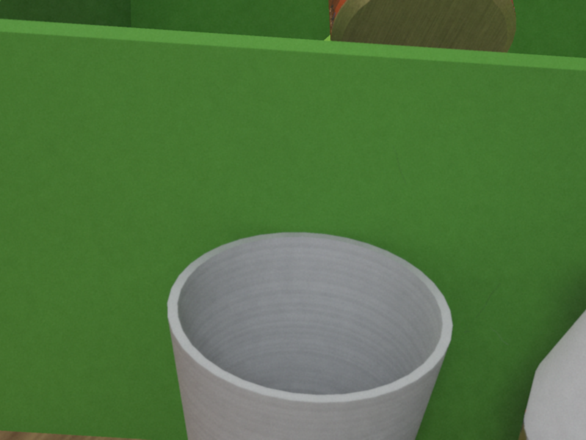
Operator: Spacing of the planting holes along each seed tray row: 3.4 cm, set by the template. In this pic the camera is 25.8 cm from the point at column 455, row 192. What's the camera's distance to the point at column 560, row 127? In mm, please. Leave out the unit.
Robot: 248
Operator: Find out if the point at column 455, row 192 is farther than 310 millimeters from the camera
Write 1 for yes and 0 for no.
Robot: 0
